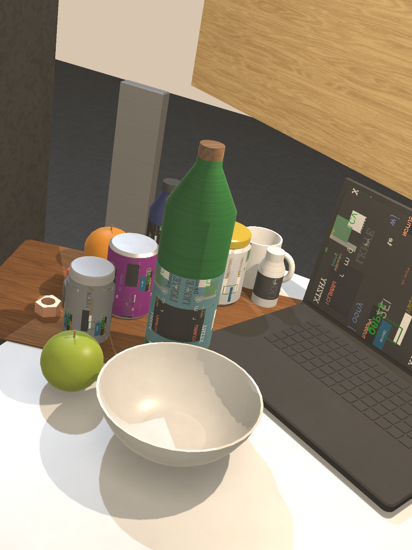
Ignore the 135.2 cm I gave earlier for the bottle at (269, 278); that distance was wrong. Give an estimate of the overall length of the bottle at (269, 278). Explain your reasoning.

Distance from the camera: about 107.2 cm
Edges: (262, 306), (277, 247)
Size in the image = sqrt((277 - 262)^2 + (306 - 247)^2) = 61 px
Focal length: about 660 px
Real size = distance from the camera * size in the image / focal length = 107.2 * 61 / 660 = 9.9 cm
